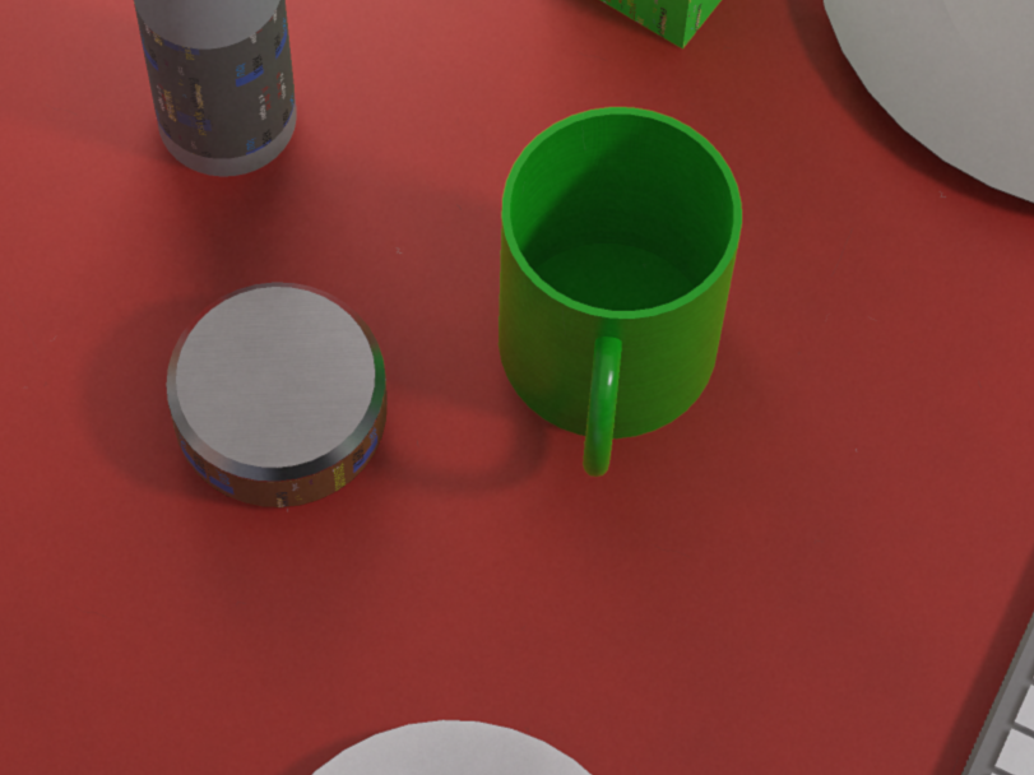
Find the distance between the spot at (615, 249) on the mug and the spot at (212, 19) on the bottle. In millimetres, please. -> Roughly 198mm
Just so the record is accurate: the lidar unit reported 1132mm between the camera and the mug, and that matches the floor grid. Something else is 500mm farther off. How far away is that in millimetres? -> 1632mm
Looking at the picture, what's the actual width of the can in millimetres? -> Roughly 83mm
